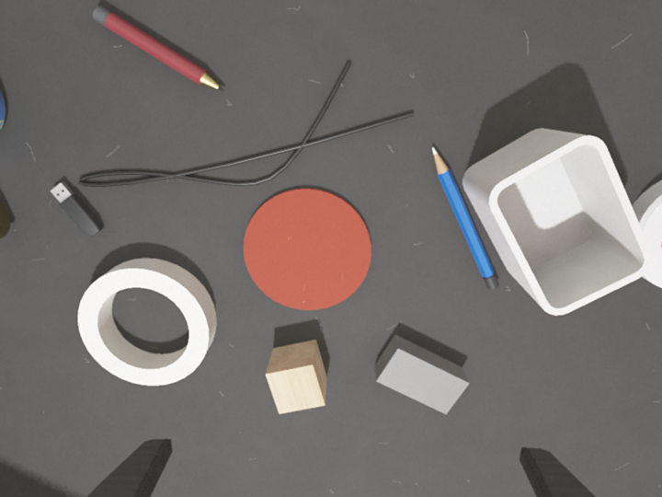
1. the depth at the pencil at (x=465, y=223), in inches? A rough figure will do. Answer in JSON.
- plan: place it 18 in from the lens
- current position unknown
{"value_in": 13}
